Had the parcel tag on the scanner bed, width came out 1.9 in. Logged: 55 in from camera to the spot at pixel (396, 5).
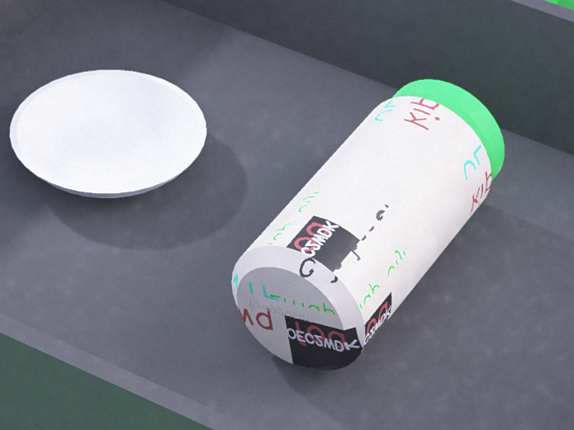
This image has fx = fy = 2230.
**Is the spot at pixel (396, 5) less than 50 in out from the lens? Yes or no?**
No.

